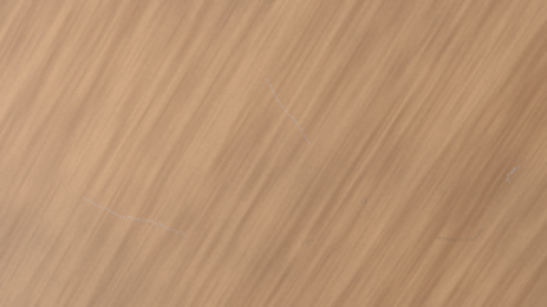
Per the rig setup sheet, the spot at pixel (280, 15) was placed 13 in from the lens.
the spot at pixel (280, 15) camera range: 13 in
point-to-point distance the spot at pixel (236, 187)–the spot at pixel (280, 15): 2 in
